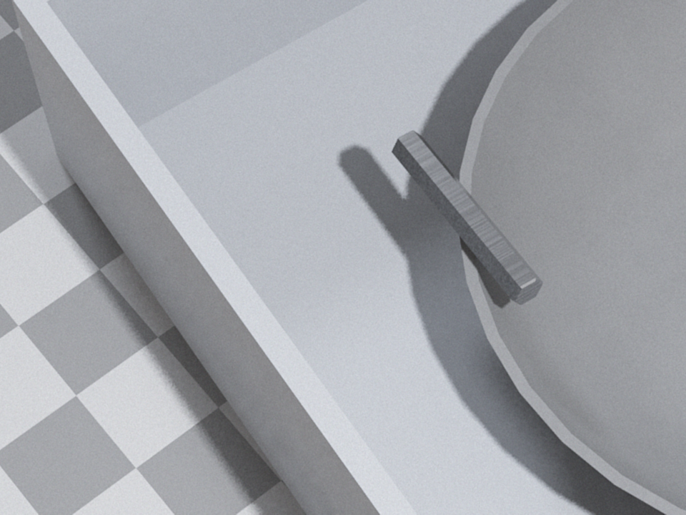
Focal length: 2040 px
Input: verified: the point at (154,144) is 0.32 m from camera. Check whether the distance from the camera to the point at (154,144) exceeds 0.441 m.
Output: Nope.
